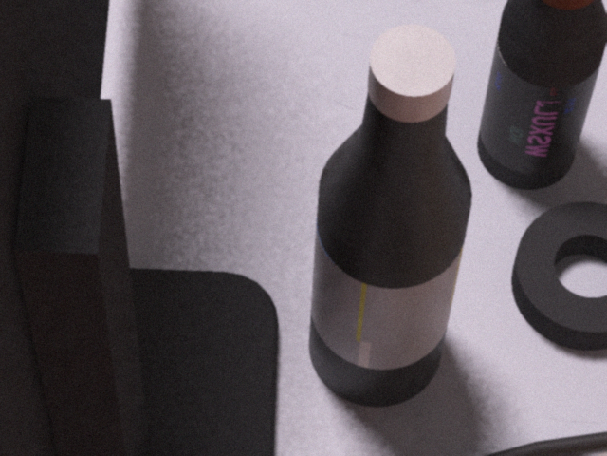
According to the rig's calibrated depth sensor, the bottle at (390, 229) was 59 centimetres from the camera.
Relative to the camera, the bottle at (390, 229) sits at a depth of 59 centimetres.
